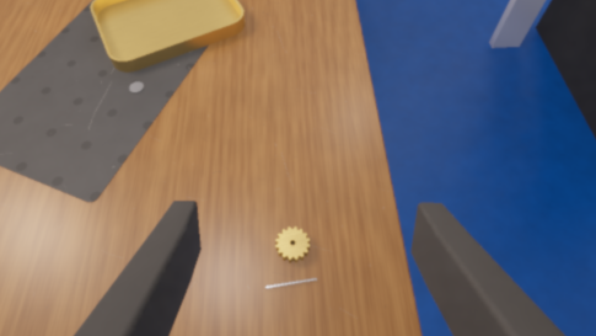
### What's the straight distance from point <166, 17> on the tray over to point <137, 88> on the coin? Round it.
15 cm

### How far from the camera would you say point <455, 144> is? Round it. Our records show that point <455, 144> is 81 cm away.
81 cm

